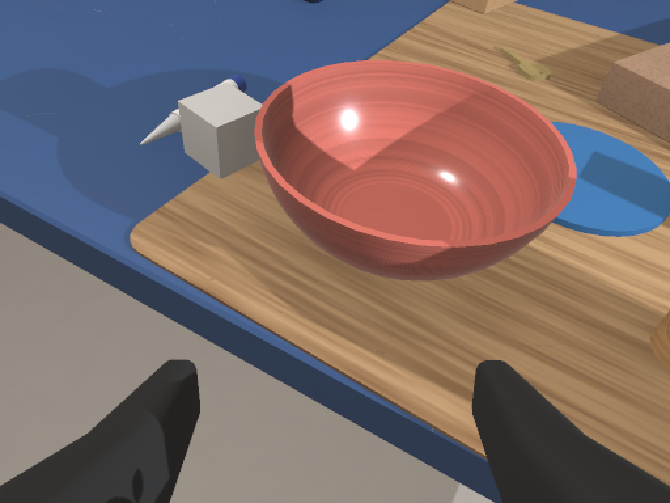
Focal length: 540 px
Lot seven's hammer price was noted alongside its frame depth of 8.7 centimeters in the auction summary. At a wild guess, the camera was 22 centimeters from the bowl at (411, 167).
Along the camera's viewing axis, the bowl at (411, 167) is 29.1 centimeters out.
